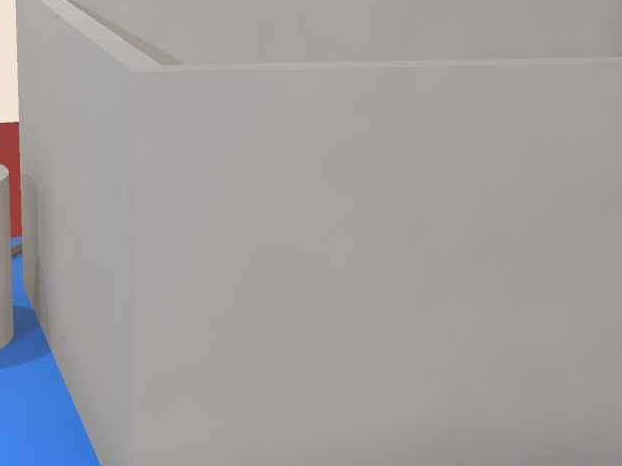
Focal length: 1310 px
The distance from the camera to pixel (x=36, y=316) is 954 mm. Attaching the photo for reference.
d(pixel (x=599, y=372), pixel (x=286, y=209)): 210 mm
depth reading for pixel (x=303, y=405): 656 mm
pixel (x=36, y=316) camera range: 954 mm
